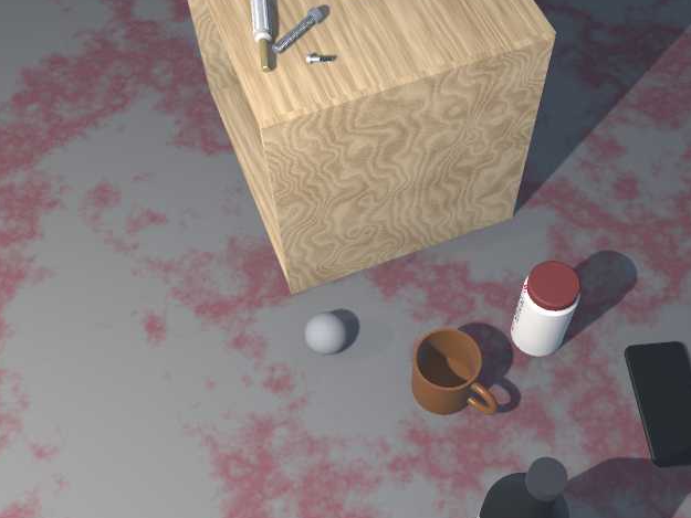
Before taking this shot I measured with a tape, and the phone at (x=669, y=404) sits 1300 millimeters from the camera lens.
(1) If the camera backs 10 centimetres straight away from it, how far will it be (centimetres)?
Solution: 140 centimetres
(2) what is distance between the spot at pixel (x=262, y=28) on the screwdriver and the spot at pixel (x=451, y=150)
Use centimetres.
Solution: 32.4 centimetres
